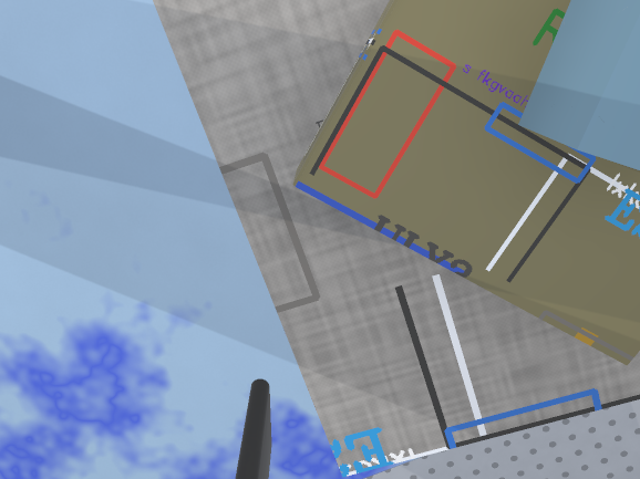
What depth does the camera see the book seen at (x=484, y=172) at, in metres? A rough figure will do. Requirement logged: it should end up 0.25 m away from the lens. 0.2 m
